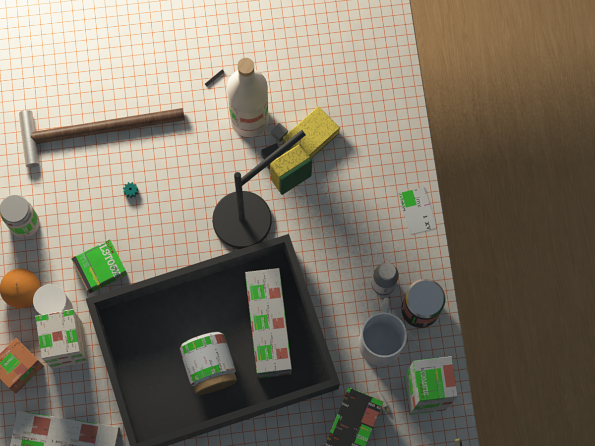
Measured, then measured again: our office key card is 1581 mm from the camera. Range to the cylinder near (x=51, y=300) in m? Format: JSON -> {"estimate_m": 2.7}
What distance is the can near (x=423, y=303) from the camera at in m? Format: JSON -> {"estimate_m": 2.69}
